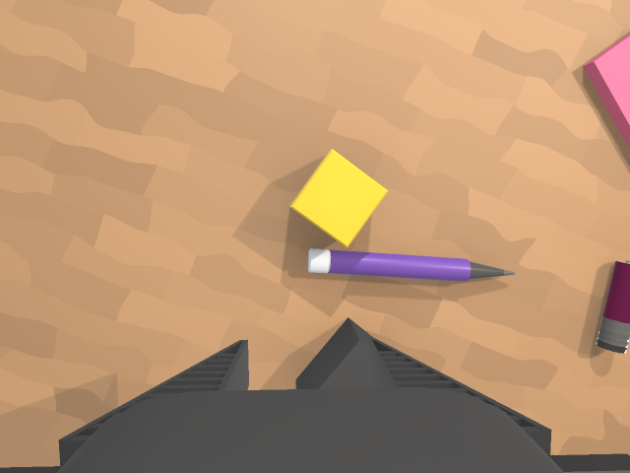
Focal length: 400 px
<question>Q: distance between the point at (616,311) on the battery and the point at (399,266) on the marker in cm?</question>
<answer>13 cm</answer>
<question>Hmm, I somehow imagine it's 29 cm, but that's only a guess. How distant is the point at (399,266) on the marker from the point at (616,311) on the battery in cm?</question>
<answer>13 cm</answer>
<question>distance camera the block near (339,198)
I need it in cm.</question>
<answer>18 cm</answer>
